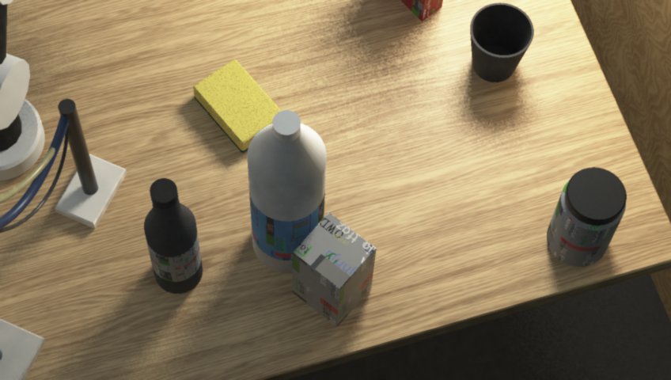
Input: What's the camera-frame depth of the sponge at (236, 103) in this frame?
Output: About 1.87 metres.
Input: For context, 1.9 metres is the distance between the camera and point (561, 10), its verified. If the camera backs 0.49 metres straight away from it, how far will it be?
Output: 2.39 metres.
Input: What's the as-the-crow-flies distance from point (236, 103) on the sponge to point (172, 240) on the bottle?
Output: About 0.27 metres.
